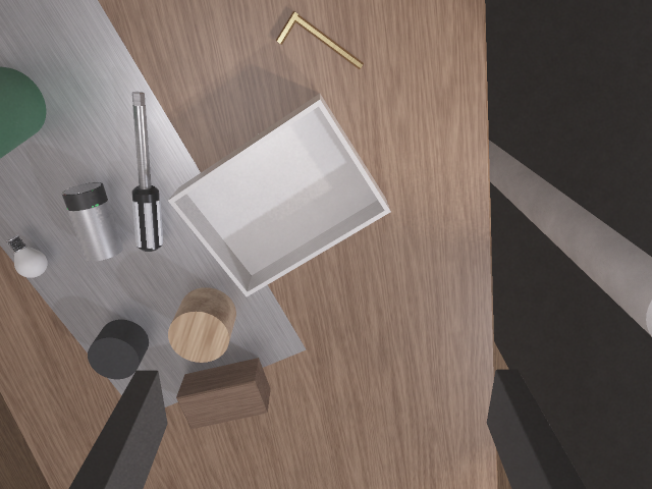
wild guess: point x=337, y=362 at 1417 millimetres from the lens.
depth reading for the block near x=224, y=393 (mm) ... 494
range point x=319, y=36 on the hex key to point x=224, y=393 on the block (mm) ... 333
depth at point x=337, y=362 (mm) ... 529
